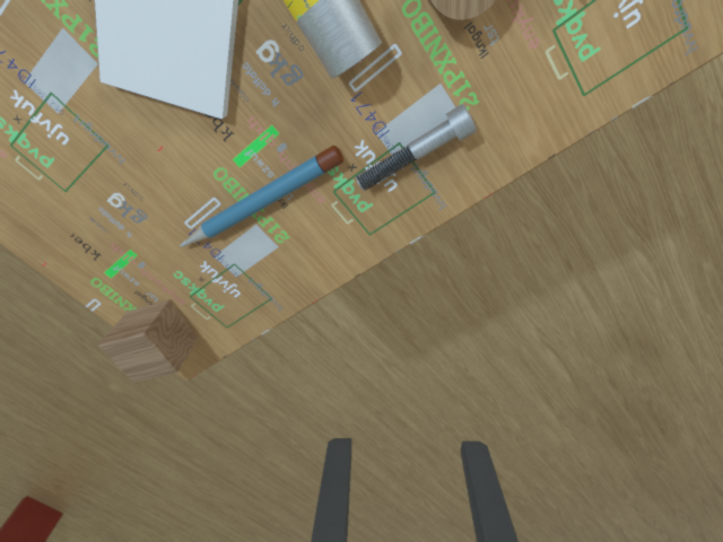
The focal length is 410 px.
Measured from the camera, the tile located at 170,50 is 23.7 cm away.
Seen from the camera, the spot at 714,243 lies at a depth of 106.2 cm.
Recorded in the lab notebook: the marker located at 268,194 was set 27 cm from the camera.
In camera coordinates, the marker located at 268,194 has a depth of 27 cm.
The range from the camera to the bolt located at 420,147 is 24.4 cm.
